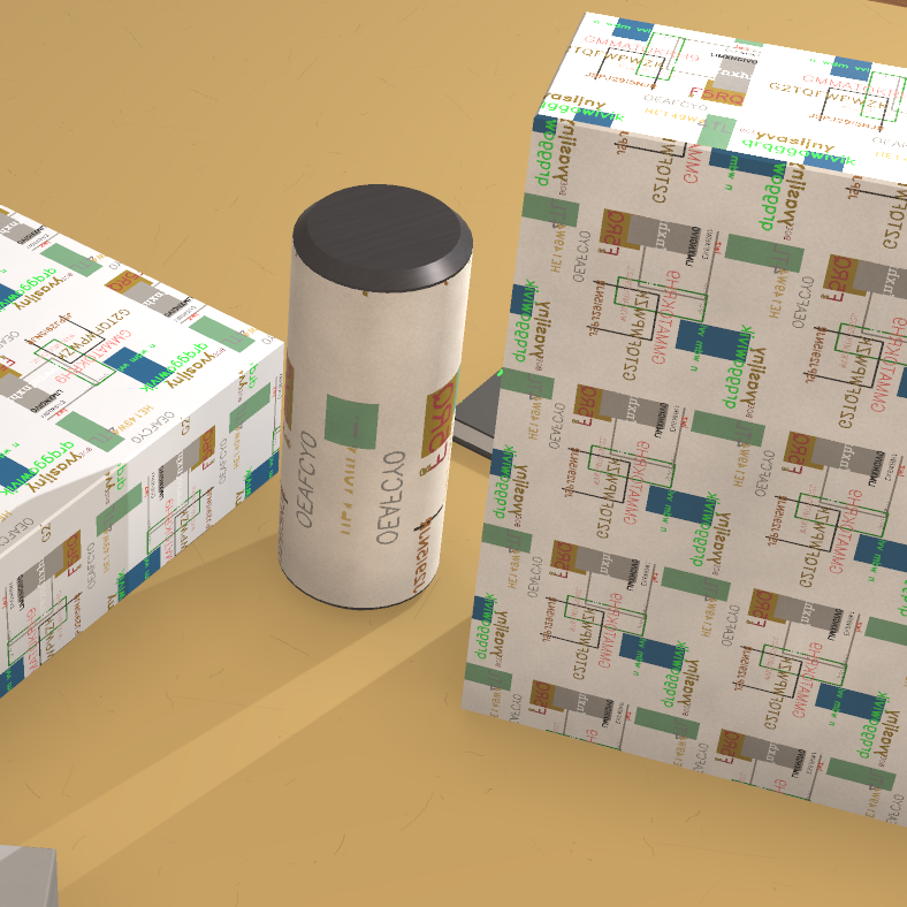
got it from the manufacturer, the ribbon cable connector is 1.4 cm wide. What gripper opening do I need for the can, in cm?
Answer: 5.2 cm
